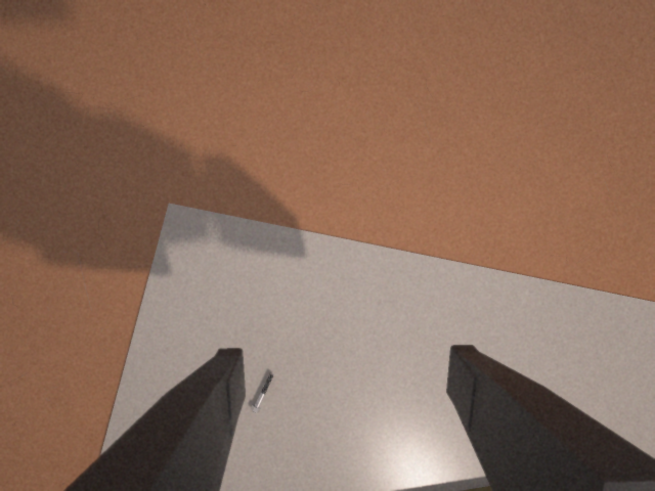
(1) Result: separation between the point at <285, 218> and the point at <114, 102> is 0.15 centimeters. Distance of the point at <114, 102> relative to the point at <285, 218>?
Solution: About 12.7 centimeters, going by the photo. Is 0.15 centimeters a typo?
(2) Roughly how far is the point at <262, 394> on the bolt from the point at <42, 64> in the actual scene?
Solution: 23.8 centimeters.
